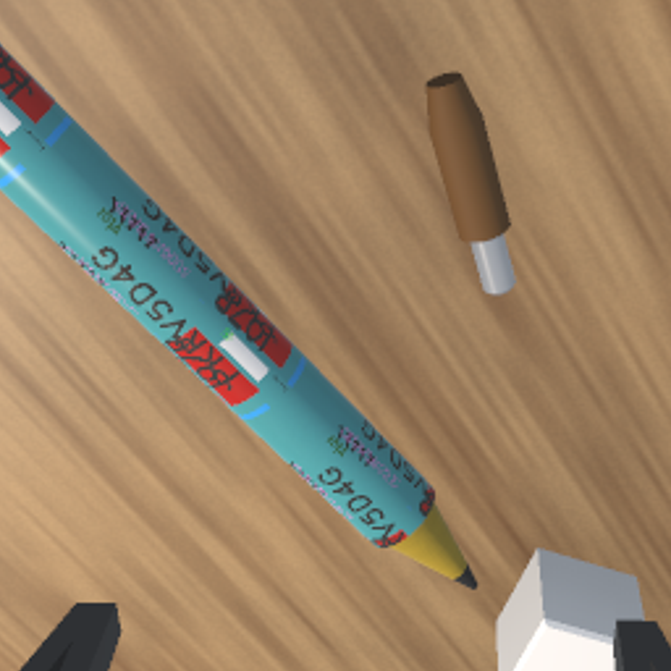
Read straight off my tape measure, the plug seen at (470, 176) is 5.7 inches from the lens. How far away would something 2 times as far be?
That would be 11.4 inches.
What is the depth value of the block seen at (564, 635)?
The depth is 6.6 inches.
